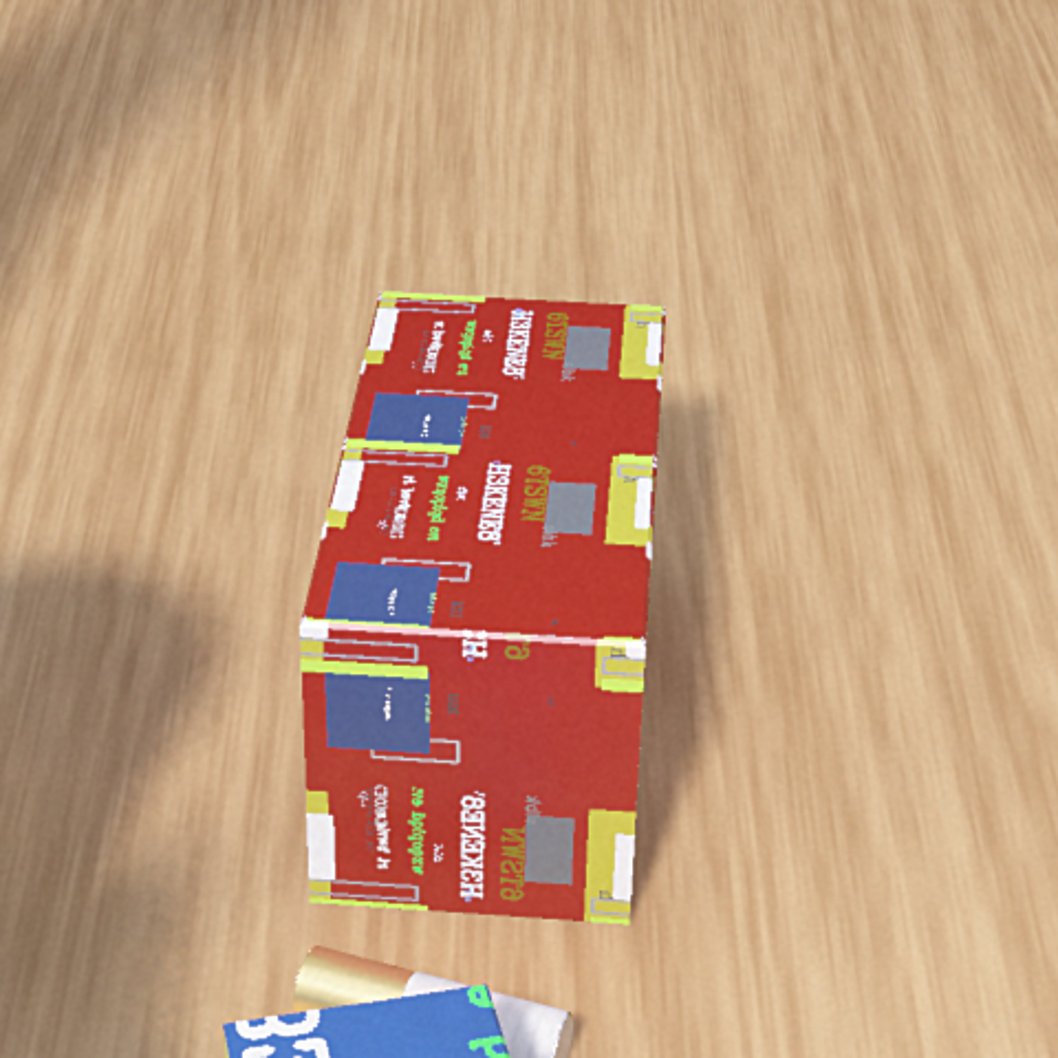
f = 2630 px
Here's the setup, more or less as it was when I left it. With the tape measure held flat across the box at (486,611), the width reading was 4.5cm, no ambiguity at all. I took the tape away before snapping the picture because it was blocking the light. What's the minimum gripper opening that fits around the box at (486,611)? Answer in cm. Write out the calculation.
True size ≈ 4.5 cm, as given
So the width is 4.5 cm.
